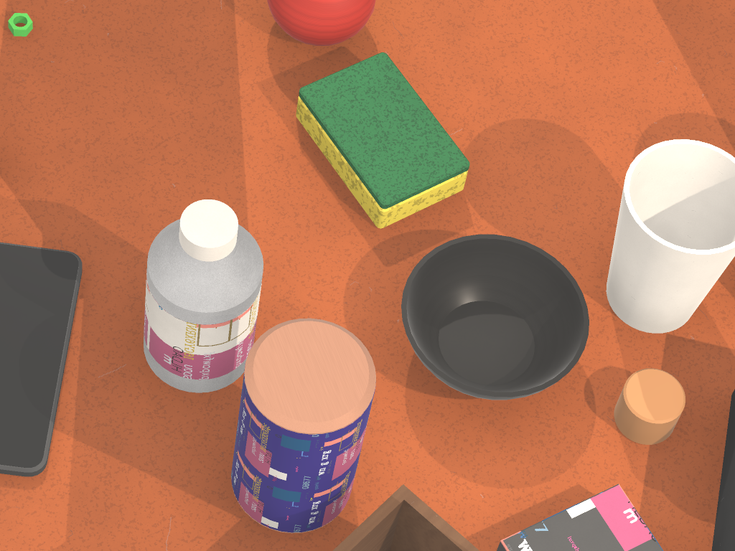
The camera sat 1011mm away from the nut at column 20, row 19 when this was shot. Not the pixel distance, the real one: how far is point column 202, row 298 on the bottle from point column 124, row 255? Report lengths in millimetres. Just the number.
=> 101
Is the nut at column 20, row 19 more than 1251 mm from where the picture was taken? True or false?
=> false
